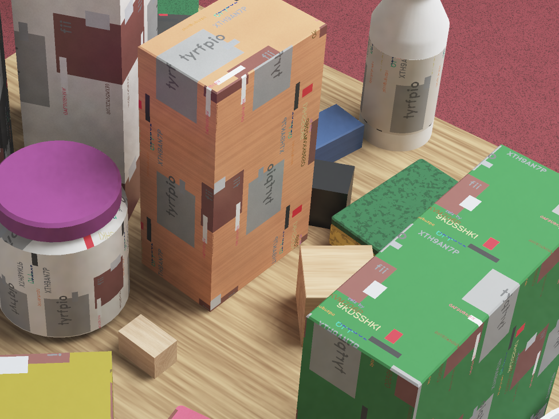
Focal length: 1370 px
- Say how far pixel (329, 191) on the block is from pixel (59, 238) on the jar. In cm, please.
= 20
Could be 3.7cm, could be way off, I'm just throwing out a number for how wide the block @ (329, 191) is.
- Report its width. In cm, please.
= 2.6
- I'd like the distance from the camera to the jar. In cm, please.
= 77.6
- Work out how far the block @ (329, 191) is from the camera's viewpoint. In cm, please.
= 88.7
